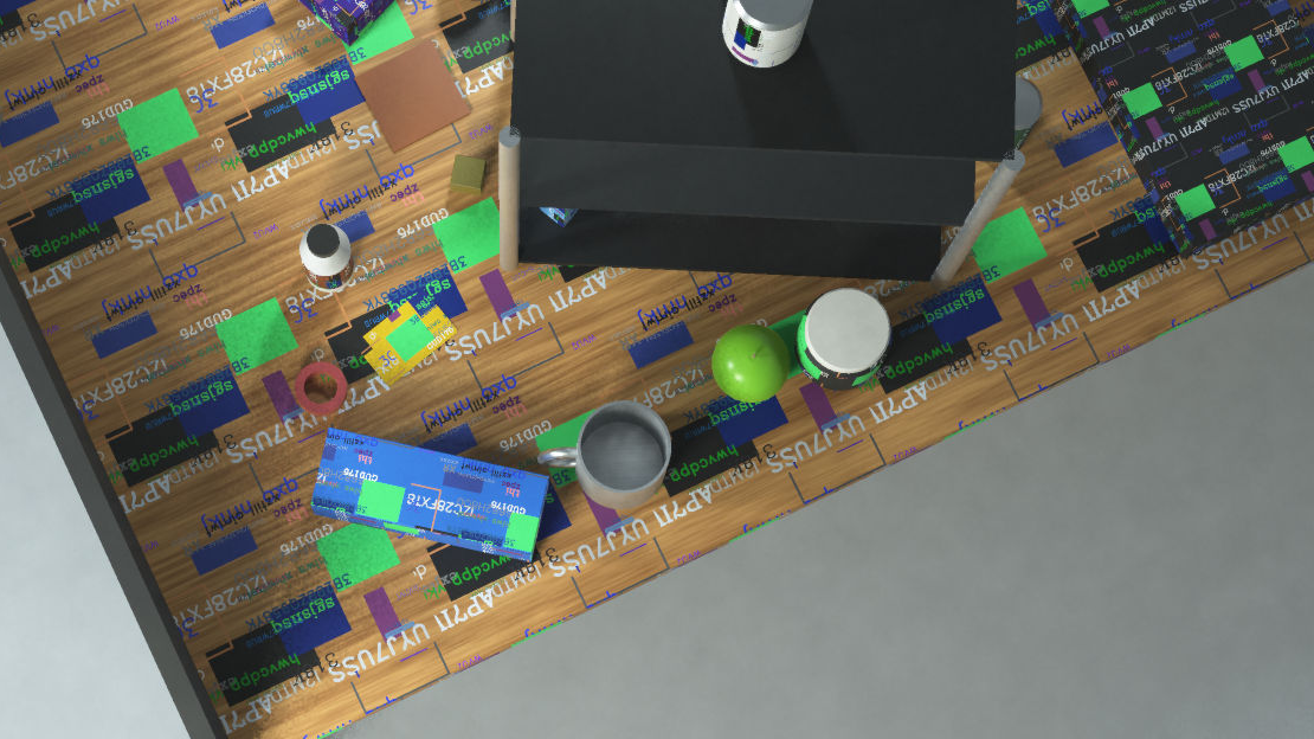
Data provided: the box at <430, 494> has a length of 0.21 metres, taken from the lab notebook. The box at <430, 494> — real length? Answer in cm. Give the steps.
True size: about 21.0 cm (given)
Answer: 21.0 cm
